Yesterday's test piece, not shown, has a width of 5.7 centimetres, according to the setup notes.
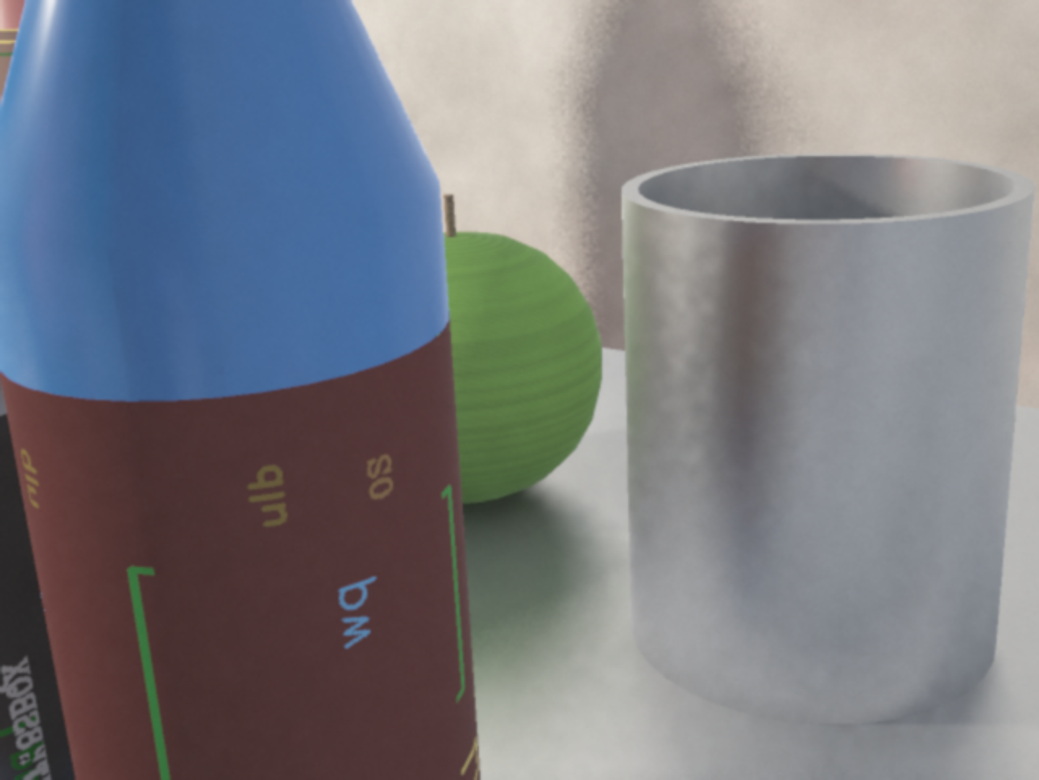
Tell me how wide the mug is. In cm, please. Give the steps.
Distance from the camera ~ 22.7 cm
Edge pixels: (627, 438), (1012, 438)
Apparent span = 1012 - 627 = 385 px
Focal length ~ 1260 px
True span = distance from the camera * apparent span / focal length = 22.7 * 385 / 1260 = 6.9 cm
